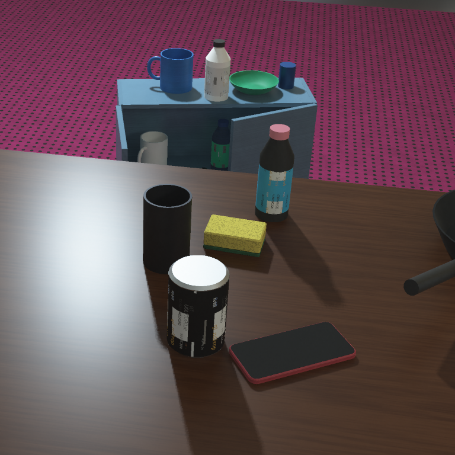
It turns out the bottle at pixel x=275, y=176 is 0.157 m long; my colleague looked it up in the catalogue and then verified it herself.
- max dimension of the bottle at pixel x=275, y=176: 0.157 m
